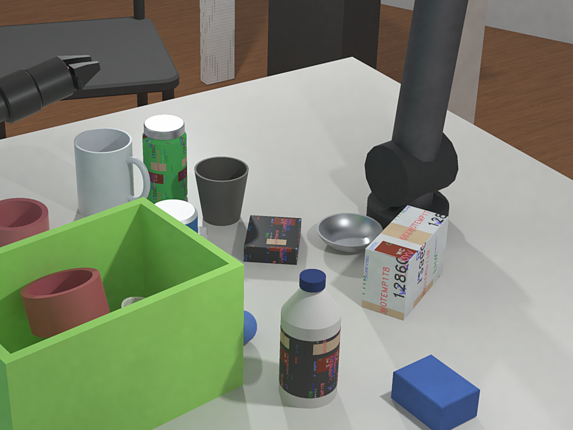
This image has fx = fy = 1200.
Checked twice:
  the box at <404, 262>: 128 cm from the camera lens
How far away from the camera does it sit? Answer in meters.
1.28
